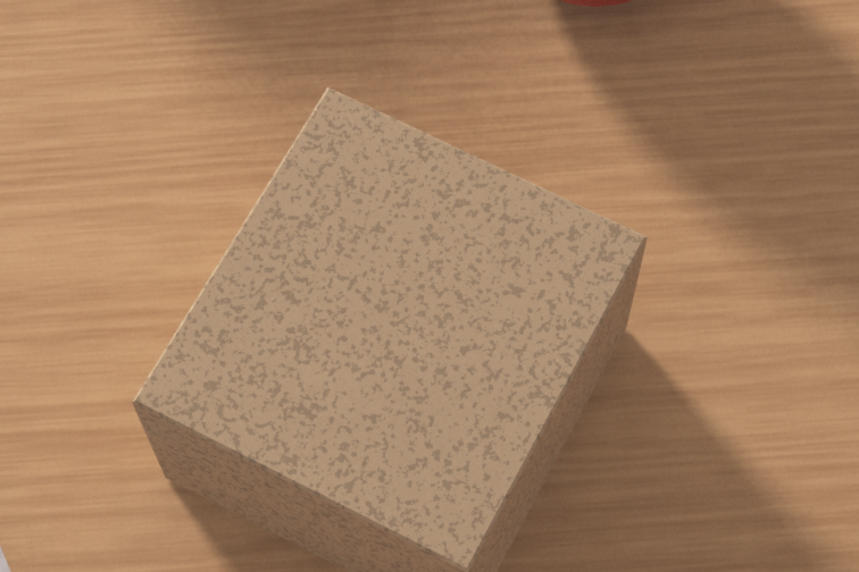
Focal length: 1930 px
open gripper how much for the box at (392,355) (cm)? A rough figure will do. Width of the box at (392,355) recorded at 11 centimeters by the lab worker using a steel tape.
11 centimeters
